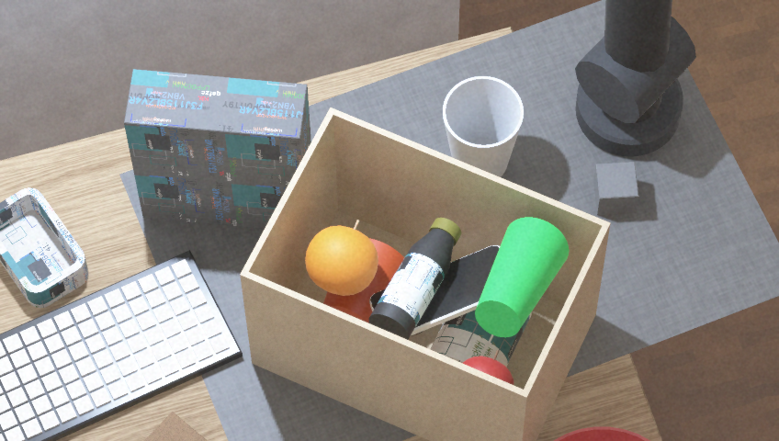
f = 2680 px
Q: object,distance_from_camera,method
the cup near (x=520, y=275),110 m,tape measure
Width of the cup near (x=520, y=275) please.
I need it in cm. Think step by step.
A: 110 m can't be right, so I'll go by the picture.
Depth ≈ 257.1 cm
Opposite edges: (494, 261), (543, 293)
Span in the image = √((543 − 494)² + (293 − 261)²) = 59 px
Actual span = depth × span in the image ÷ focal length = 257.1 × 59 ÷ 2680 = 5.7 cm
